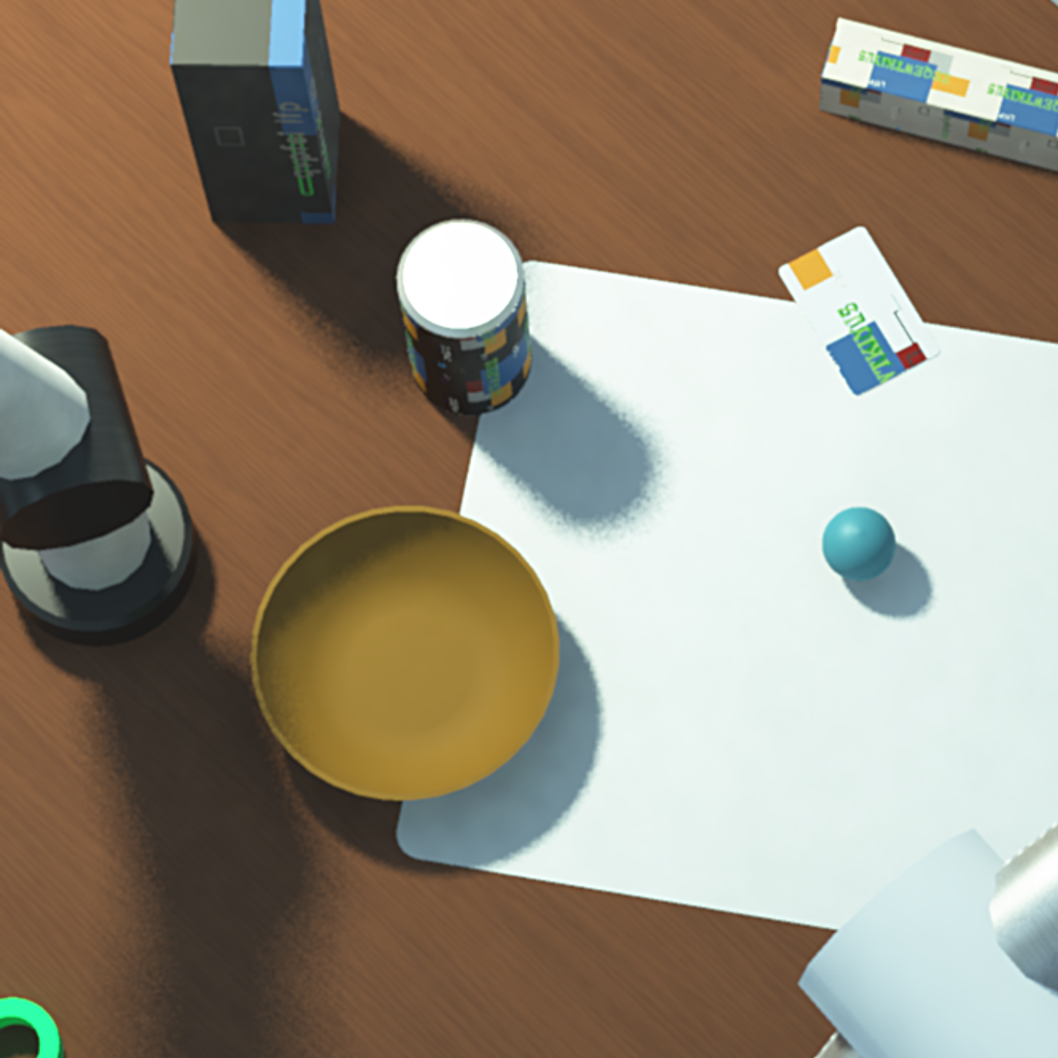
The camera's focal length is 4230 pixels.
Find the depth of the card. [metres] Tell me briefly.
Roughly 2.31 meters.
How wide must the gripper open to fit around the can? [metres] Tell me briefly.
About 0.06 meters across.
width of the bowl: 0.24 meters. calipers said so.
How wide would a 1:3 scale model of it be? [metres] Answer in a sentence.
It works out to 0.08 meters.
